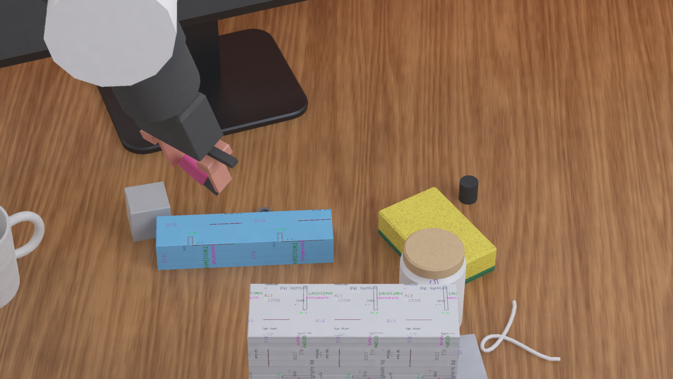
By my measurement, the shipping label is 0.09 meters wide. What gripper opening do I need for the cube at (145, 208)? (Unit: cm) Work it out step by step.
Distance: about 177.4 cm
Edges: (127, 215), (169, 208)
Apparent size = sqrt((169 - 127)^2 + (215 - 208)^2) = 43 px
Focal length: about 1710 px
Actual size = distance * apparent size / focal length = 177.4 * 43 / 1710 = 4.5 cm
